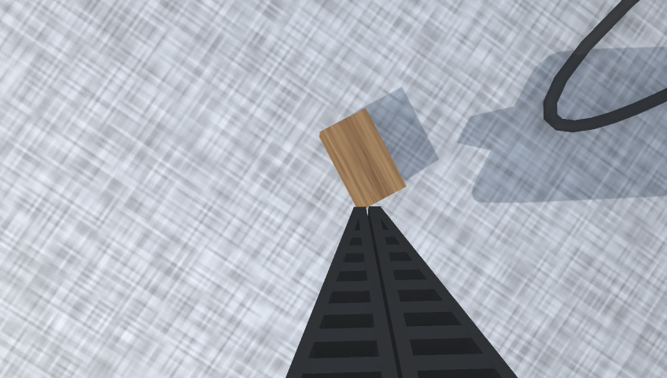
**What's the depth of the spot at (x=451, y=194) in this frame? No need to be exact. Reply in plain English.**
The depth of the spot at (x=451, y=194) is 19 cm.

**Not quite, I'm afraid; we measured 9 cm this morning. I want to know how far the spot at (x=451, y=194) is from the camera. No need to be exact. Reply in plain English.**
The distance from the camera to the spot at (x=451, y=194) is 9 cm.

